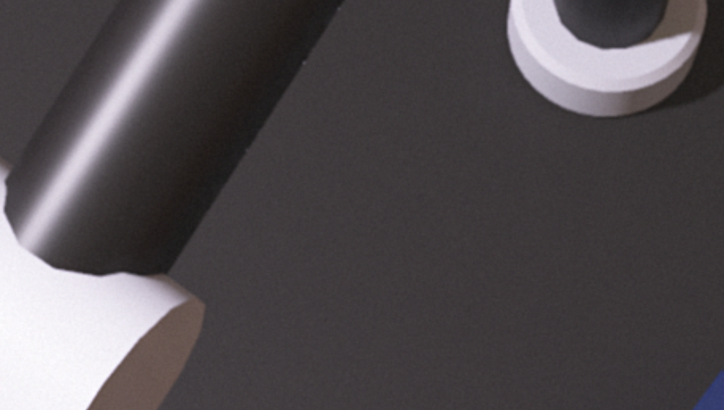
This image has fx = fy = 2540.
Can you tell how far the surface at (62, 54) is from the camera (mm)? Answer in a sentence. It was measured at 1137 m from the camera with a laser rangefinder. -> About 1137 mm, going by the photo. Is 1137 m a typo?
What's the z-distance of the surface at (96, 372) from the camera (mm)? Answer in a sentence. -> It's about 633 mm away.
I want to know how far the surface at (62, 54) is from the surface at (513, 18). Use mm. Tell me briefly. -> About 203 mm, straight-line.
